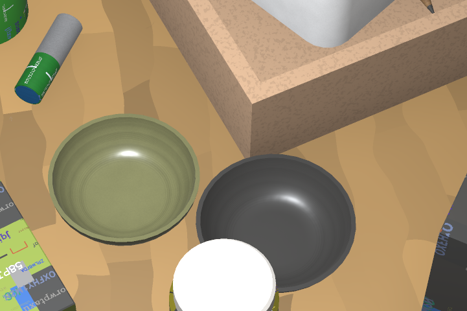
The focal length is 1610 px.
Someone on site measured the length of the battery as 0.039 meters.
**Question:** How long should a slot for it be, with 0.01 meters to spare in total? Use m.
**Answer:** That comes to 0.049 meters.

